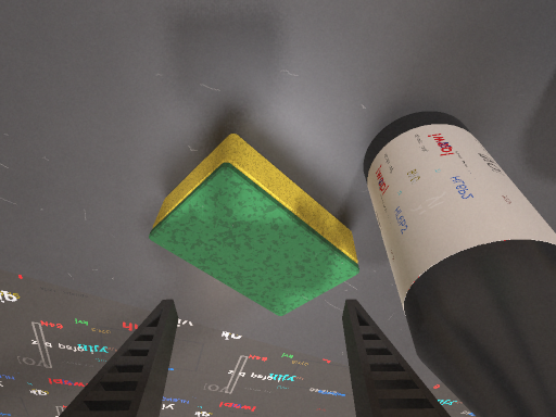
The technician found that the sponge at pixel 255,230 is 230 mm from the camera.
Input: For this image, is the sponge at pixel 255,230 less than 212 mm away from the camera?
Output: No.
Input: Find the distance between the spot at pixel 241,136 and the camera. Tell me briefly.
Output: Depth: 234 mm.
